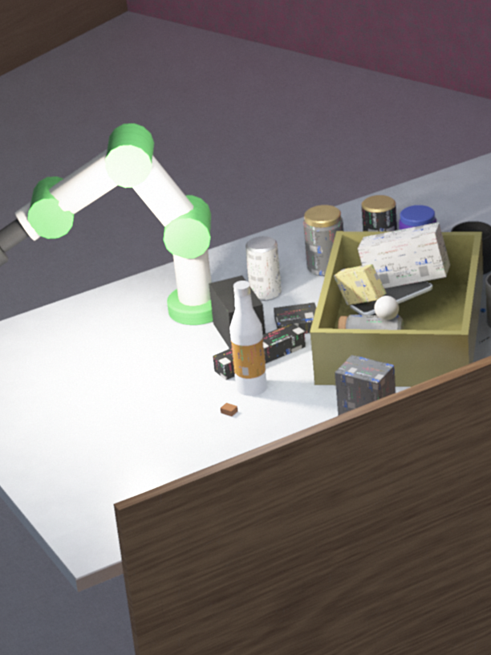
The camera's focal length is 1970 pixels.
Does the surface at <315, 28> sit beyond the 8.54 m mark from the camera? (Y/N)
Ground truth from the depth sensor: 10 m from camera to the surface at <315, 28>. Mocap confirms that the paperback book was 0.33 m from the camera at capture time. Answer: Y.
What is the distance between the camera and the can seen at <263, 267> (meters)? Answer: 5.47 m.
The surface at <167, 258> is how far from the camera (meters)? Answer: 8.4 m.
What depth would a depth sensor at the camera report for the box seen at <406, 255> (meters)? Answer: 5.31 m.
